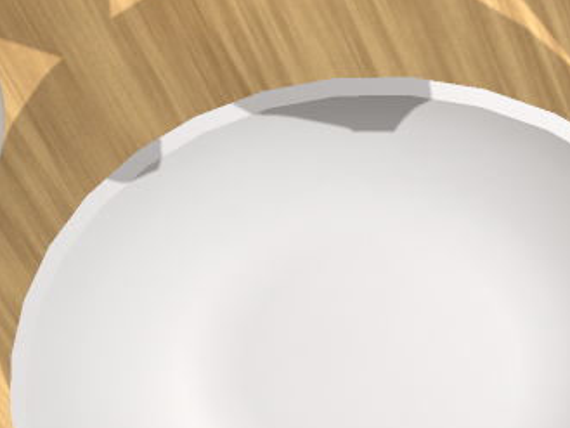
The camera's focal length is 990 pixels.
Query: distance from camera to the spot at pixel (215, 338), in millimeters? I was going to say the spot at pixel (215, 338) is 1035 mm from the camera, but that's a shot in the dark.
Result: 209 mm
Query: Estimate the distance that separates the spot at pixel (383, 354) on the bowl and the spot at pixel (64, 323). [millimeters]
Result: 64 mm
